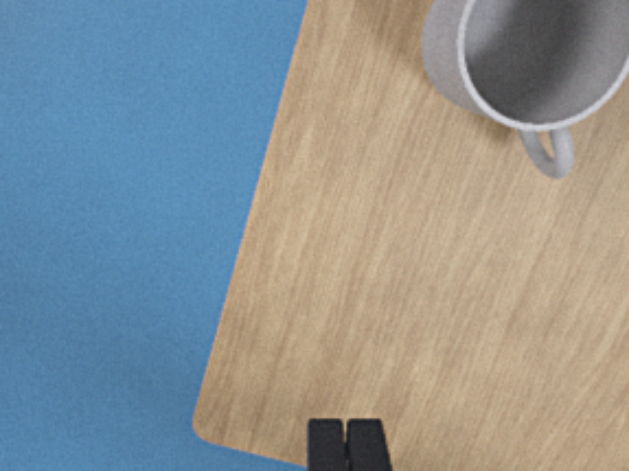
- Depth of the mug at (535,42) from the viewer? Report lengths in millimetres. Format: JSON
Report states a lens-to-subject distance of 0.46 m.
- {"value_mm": 460}
